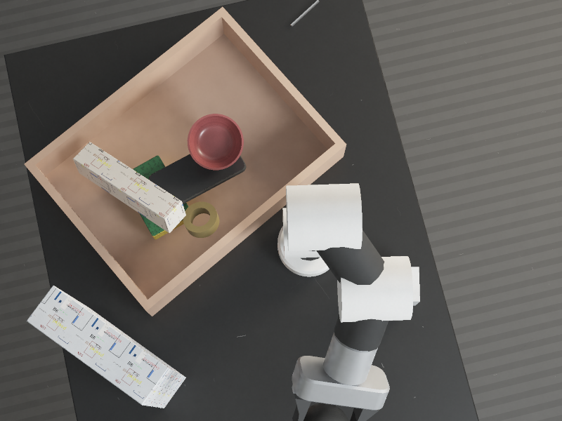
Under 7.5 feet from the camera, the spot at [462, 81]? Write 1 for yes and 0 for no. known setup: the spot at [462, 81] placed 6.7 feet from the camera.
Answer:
1
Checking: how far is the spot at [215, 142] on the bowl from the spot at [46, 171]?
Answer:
0.7 feet
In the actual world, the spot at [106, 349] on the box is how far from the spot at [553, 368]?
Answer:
3.8 feet
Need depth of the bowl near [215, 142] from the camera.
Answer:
4 feet
